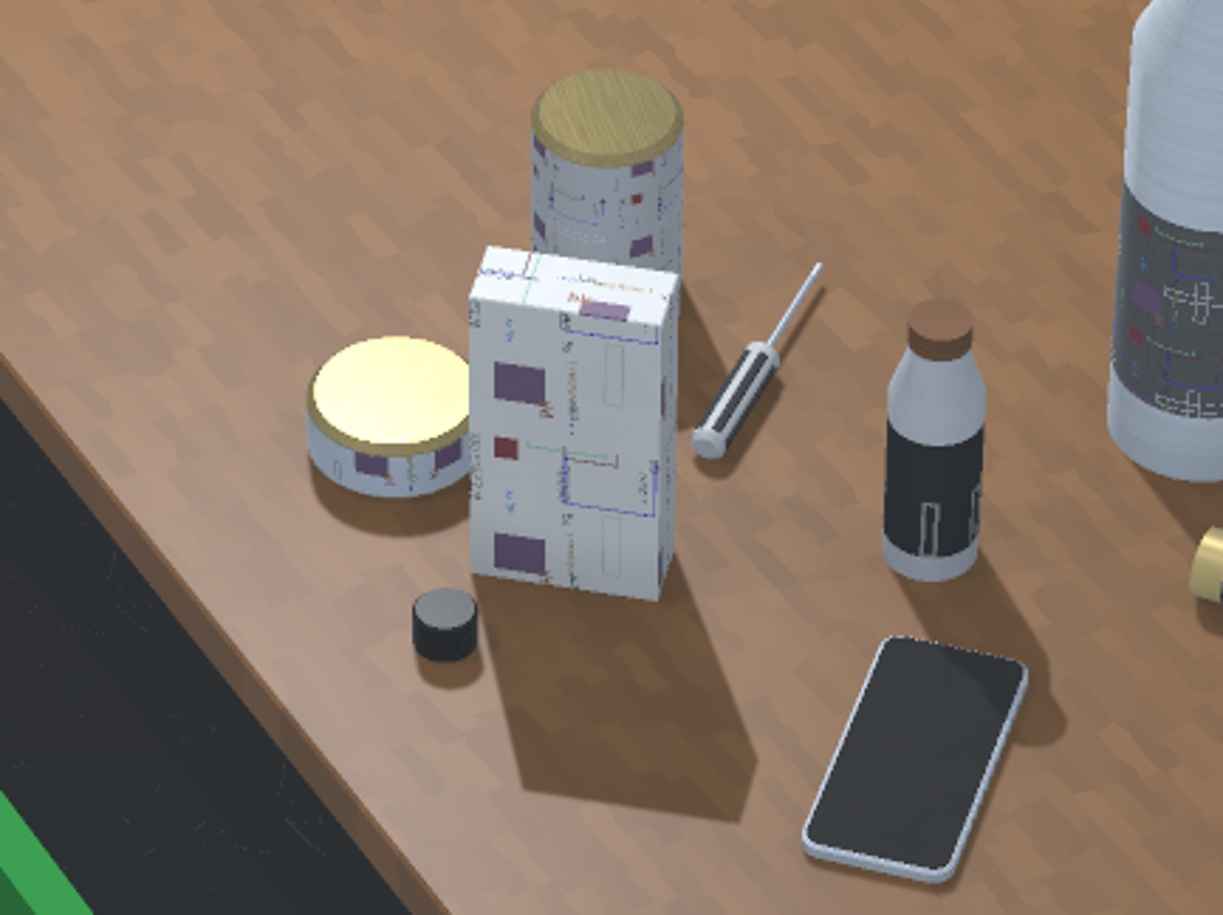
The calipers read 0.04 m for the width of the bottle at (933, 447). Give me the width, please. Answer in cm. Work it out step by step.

Actual size ≈ 4.0 cm (from the question)
So the width is 4.0 cm.
